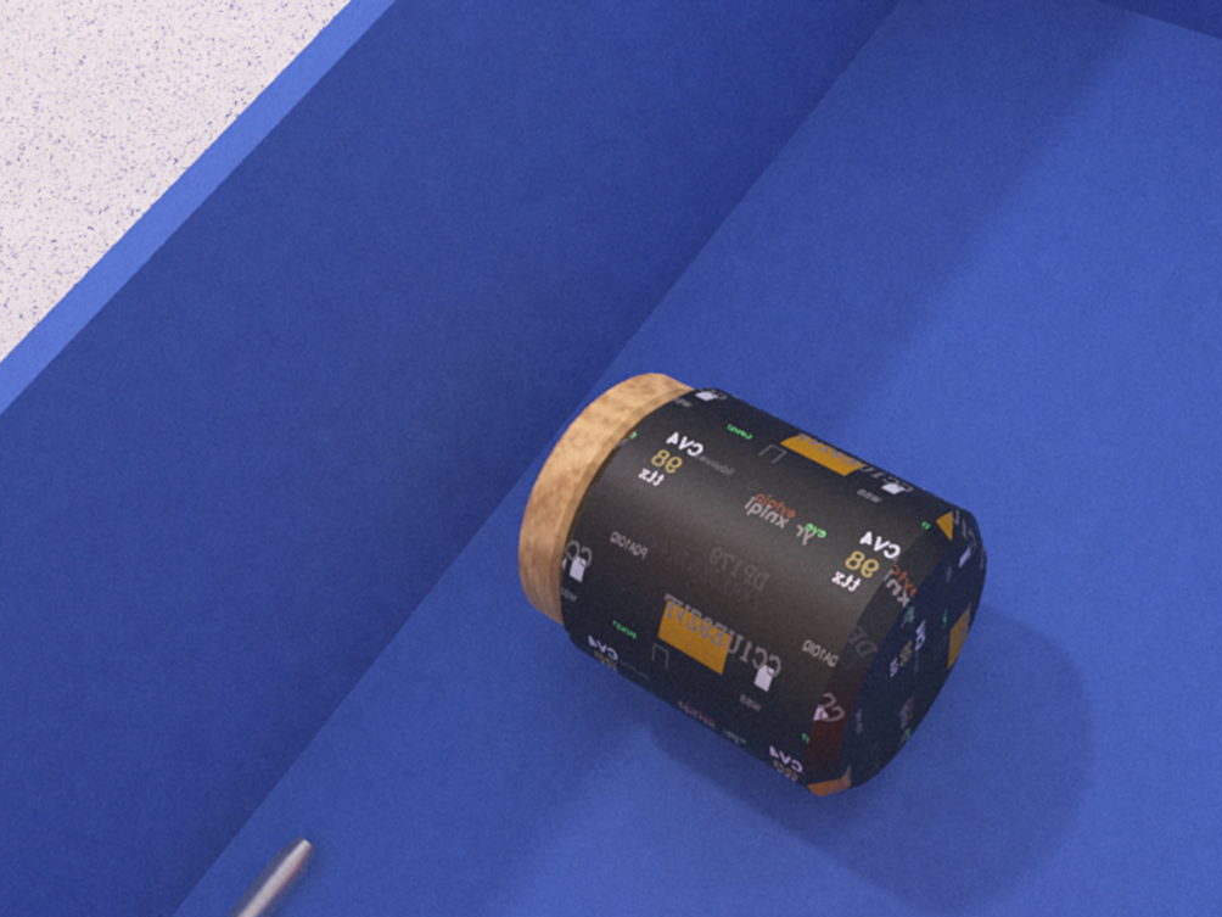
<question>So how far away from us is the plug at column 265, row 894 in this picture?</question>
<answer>16 inches</answer>
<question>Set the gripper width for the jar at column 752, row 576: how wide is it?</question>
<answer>3.1 inches</answer>
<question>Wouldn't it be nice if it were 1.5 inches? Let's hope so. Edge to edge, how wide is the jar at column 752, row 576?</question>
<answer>3.1 inches</answer>
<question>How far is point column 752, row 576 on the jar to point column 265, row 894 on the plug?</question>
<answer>7 inches</answer>
